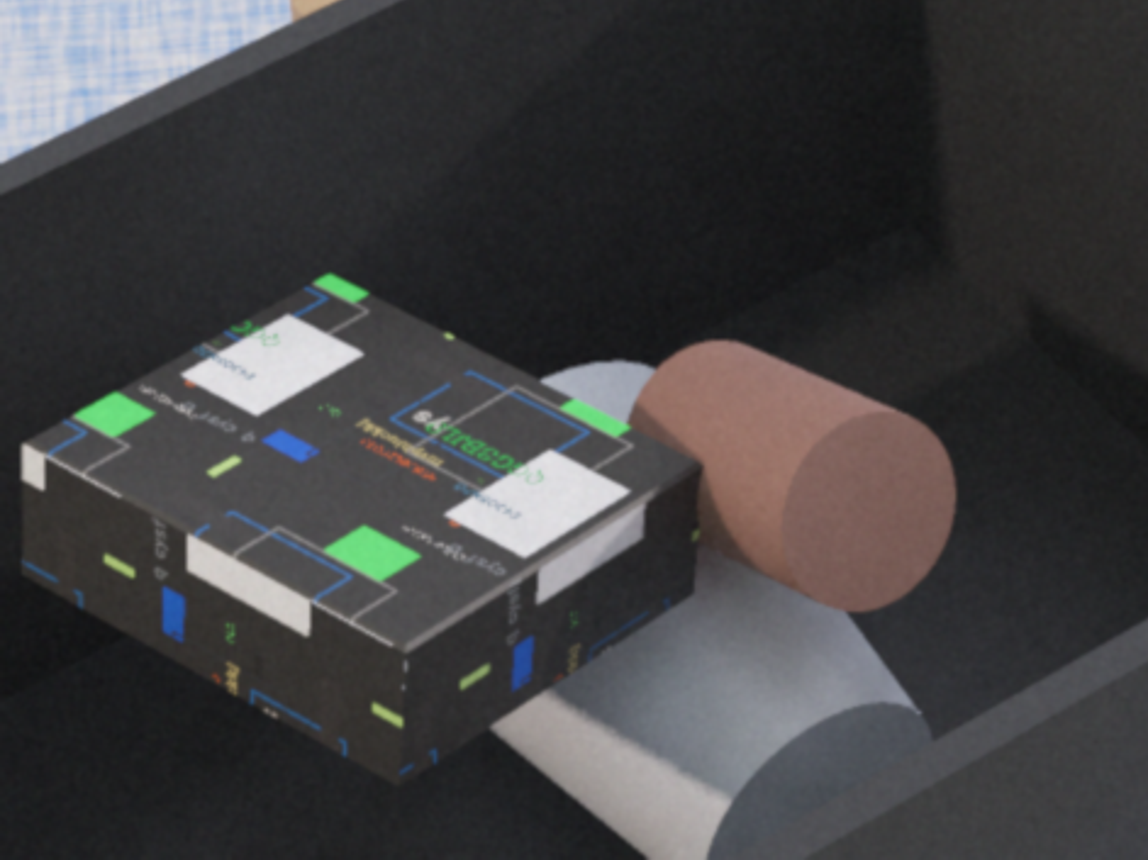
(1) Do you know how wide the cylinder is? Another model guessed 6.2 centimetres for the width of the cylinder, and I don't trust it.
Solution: 3.2 centimetres
